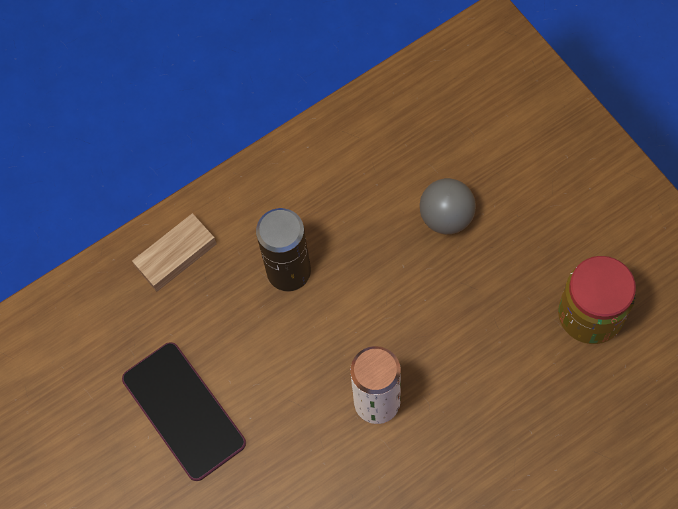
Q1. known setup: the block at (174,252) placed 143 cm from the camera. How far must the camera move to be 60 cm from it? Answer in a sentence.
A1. It works out to 83 cm.

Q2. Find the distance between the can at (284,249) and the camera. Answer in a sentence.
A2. The camera sees the can at (284,249) at a depth of 132 cm.

